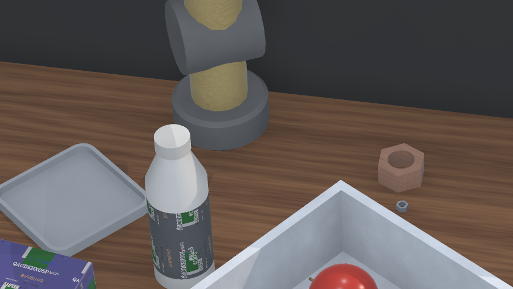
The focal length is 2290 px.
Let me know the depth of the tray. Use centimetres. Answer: 206 centimeters
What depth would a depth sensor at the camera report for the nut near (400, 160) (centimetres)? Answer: 207 centimeters
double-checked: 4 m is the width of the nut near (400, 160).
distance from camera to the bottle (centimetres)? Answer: 191 centimeters
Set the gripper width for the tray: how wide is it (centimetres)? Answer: 11 centimeters
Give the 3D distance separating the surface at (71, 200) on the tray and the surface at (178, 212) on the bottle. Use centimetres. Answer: 18 centimeters
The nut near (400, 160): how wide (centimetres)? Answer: Roughly 4 centimeters. The 4 m figure must have the wrong number or unit.
